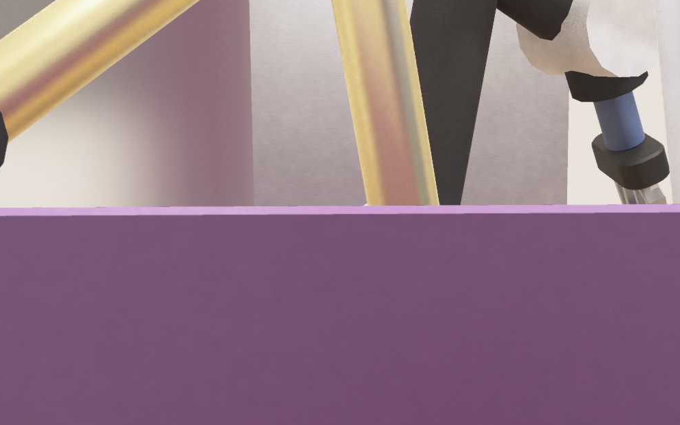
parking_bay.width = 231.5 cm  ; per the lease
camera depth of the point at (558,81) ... 203.9 cm
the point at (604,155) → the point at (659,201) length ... 7.8 cm
